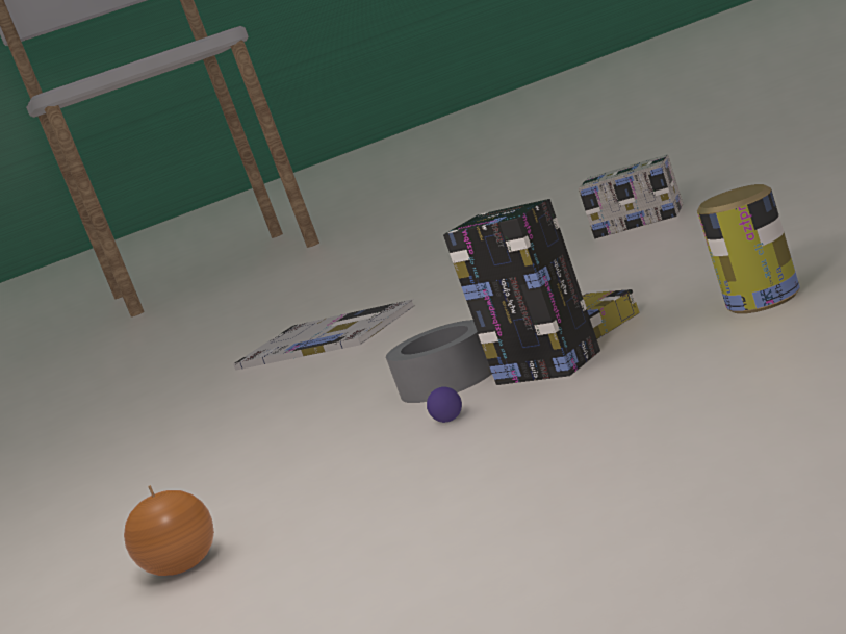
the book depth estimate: 1.86 m.
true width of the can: 0.07 m.
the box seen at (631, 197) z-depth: 1.89 m.
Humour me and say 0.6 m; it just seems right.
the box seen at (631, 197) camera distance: 1.89 m.
